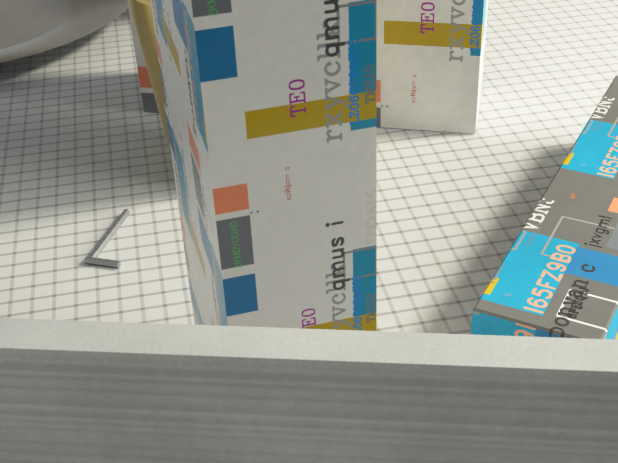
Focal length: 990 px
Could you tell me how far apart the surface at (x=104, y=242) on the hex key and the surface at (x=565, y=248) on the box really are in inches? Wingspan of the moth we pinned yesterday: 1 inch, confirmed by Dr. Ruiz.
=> 8.1 inches
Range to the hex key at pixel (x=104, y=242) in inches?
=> 17.7 inches
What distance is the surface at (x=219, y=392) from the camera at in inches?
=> 8.4 inches
